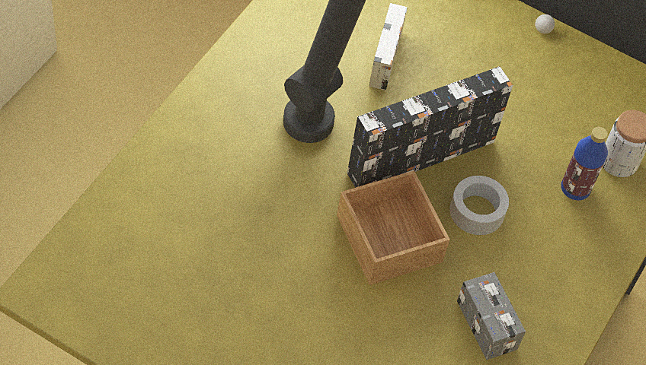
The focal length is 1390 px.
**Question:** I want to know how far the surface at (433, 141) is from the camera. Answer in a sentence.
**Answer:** It's roughly 2.78 m from the lens.

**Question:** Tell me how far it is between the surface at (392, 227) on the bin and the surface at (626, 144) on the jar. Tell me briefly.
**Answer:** roughly 0.5 m

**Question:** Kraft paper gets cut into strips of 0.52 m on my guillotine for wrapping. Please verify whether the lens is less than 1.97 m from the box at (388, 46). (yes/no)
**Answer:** no

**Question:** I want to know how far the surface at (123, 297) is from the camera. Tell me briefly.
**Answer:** Roughly 2.64 m.

